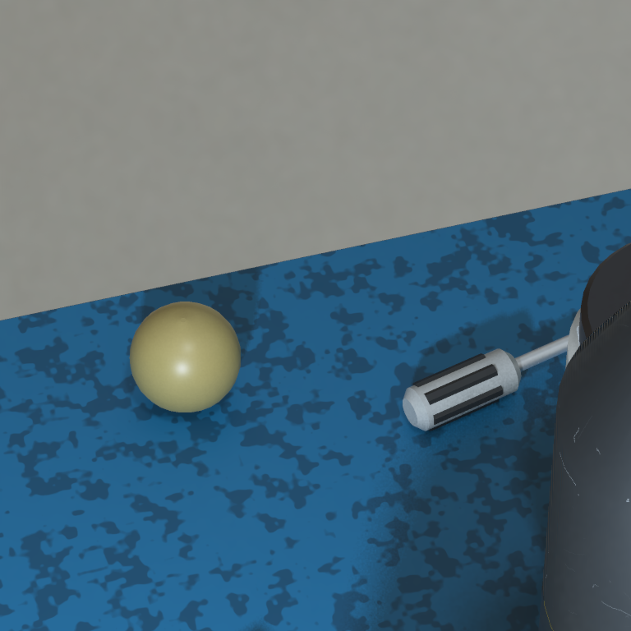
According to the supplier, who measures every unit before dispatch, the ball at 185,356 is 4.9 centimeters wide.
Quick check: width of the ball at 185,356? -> 4.9 centimeters
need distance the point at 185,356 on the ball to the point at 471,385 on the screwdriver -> 13 centimeters
